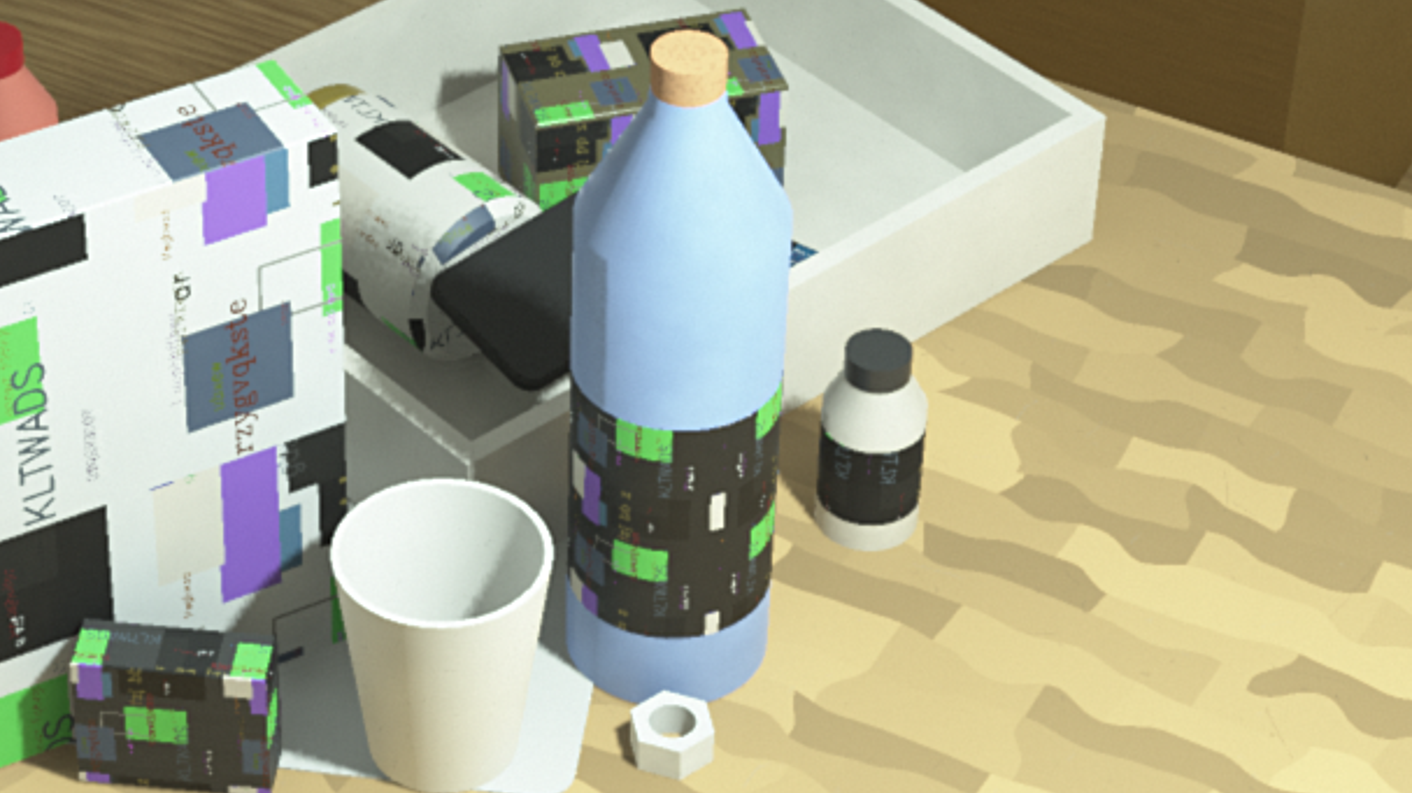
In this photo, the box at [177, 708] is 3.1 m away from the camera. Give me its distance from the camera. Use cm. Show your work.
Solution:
Depth: about 310.0 cm (as stated)
So the depth is 310.0 cm.
